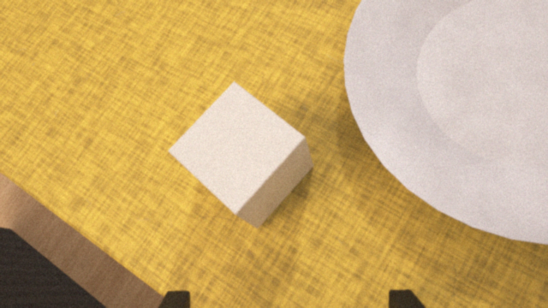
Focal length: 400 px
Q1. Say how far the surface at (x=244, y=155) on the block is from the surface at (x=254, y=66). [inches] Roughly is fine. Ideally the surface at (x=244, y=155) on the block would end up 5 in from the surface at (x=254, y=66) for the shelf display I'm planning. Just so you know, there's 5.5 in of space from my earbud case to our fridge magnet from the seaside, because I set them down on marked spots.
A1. 3

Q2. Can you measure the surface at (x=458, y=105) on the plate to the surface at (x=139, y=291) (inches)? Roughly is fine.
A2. 41

